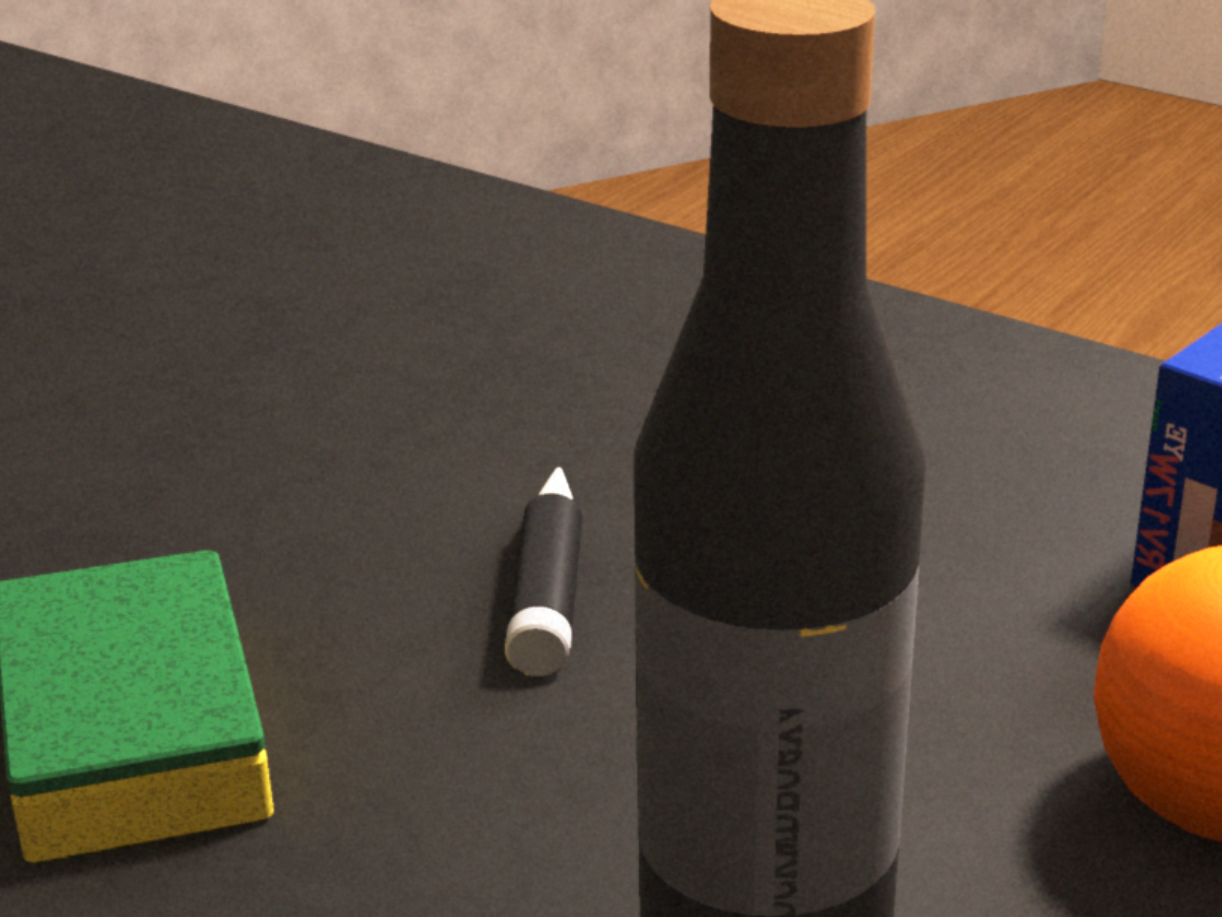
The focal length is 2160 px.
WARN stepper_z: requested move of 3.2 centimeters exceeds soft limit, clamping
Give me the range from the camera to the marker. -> Roughly 62.2 centimeters.
